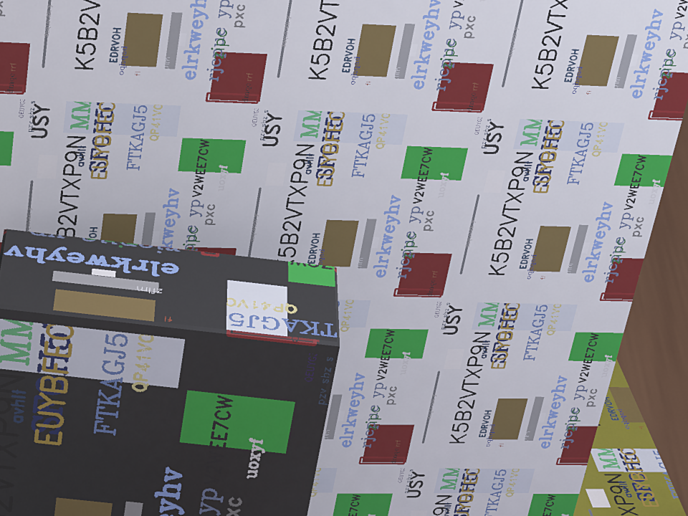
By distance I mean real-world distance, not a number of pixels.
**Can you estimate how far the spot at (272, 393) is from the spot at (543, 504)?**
15.1 cm

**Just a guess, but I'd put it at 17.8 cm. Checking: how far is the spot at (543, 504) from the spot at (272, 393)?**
15.1 cm

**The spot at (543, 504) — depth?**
74.2 cm

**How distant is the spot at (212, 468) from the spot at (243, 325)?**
4.6 cm

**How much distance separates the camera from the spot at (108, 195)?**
64.6 cm

